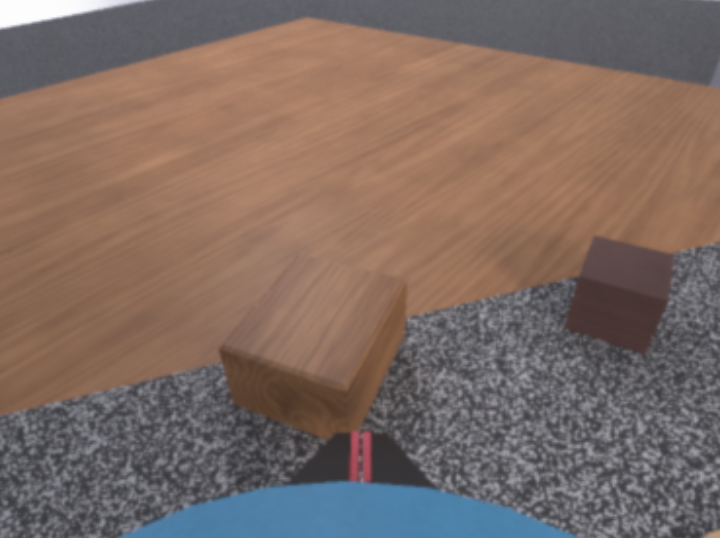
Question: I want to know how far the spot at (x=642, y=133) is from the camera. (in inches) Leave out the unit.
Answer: 14.2

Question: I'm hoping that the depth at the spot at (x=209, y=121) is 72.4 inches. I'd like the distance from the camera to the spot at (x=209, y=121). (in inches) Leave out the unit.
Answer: 15.9

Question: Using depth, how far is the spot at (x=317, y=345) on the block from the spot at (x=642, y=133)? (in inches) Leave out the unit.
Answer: 12.4

